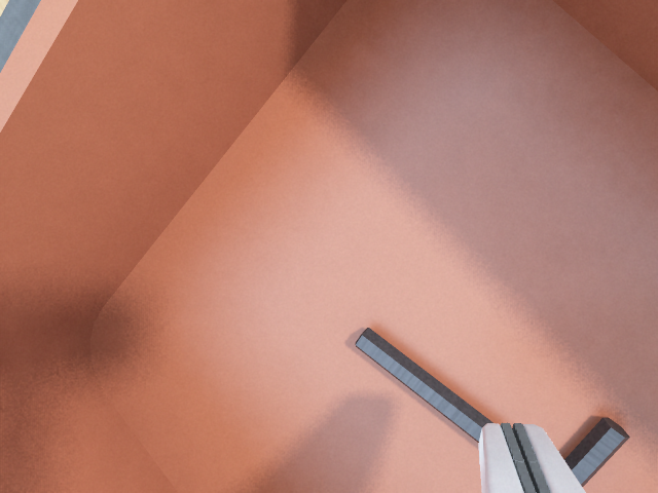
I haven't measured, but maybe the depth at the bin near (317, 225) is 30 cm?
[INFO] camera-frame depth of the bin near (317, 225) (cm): 18
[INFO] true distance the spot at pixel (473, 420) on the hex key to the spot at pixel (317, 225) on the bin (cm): 7.9
